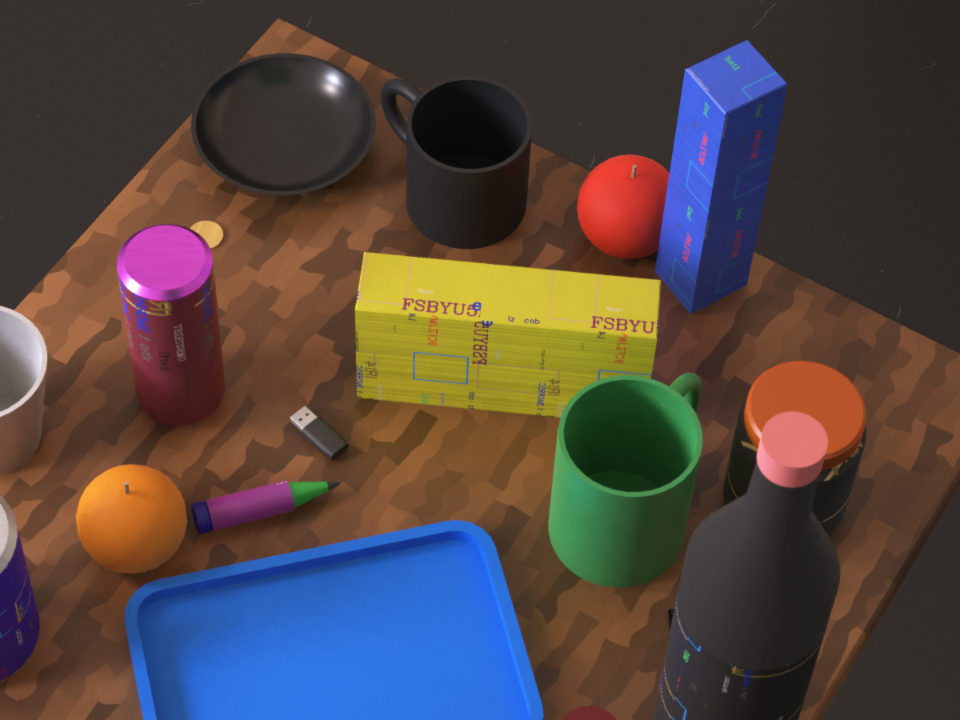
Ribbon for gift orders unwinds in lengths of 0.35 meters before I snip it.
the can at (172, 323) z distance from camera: 1.37 meters
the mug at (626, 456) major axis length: 0.12 meters
